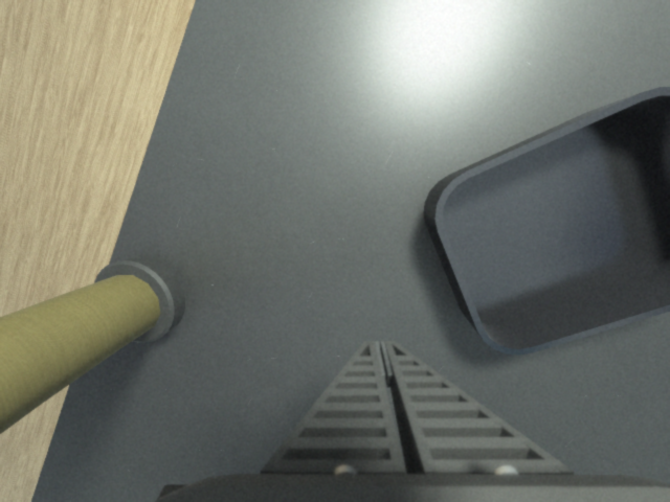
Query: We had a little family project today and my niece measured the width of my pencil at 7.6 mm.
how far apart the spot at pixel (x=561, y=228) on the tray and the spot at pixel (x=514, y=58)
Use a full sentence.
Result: Measured point to point, the spot at pixel (x=561, y=228) on the tray and the spot at pixel (x=514, y=58) are 141 mm apart.
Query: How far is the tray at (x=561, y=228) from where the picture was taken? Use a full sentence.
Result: Seen from the camera, the tray at (x=561, y=228) lies at a depth of 225 mm.
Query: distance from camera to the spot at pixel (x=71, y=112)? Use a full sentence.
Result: The camera is separated from the spot at pixel (x=71, y=112) by 915 mm.
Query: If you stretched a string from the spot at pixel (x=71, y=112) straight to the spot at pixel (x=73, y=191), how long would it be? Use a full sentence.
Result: From the spot at pixel (x=71, y=112) to the spot at pixel (x=73, y=191) it is 271 mm.
